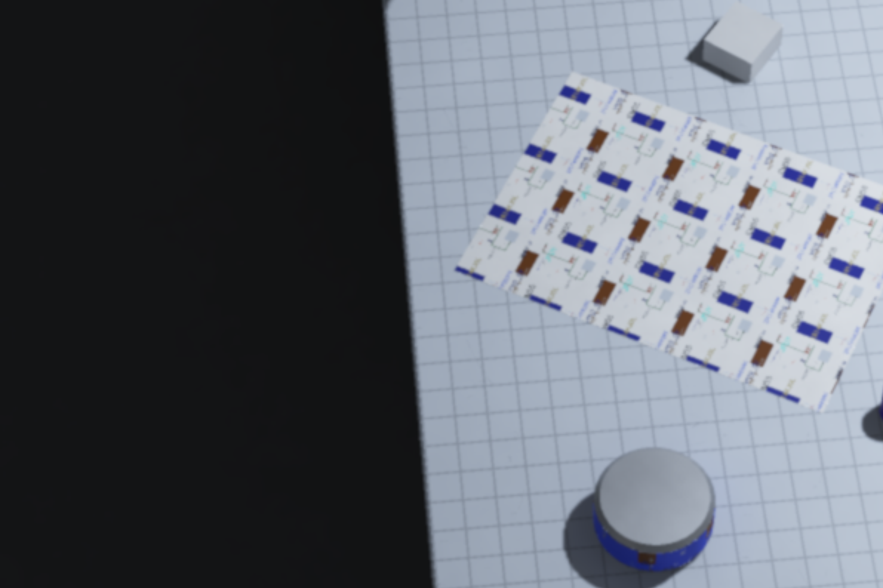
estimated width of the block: 0.05 meters
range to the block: 2.11 meters
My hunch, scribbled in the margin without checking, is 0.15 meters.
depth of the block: 2.11 meters
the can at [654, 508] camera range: 1.88 meters
